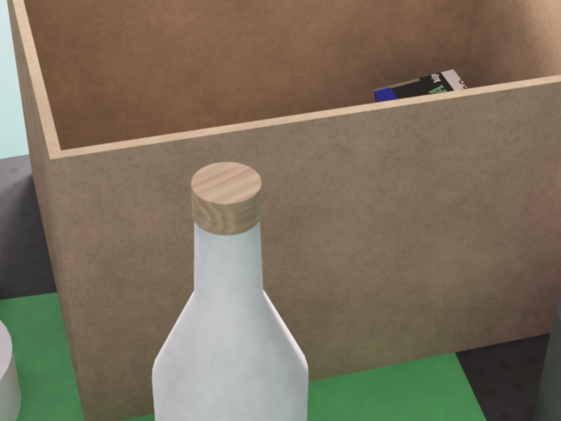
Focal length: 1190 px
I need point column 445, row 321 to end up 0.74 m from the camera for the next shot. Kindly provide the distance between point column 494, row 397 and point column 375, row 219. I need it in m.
0.165
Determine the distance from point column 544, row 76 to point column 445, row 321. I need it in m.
0.225
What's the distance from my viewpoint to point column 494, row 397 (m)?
0.821
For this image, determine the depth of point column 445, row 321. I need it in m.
0.831
